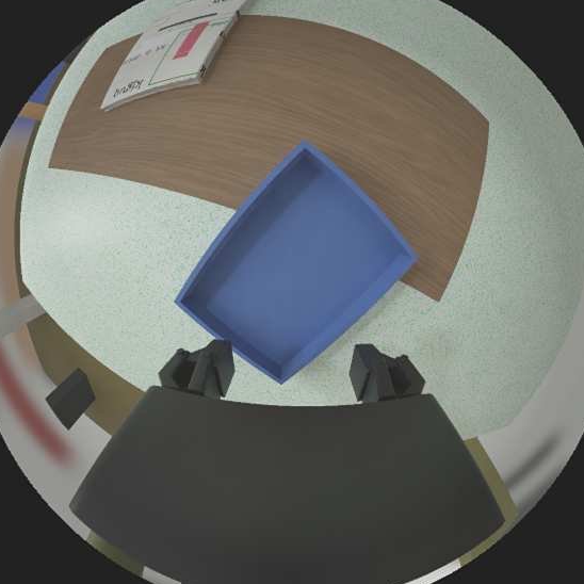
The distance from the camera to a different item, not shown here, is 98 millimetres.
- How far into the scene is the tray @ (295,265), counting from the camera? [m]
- 0.147 m
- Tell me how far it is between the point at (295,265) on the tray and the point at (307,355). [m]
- 0.071 m
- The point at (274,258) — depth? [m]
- 0.146 m
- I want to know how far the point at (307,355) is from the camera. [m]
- 0.156 m
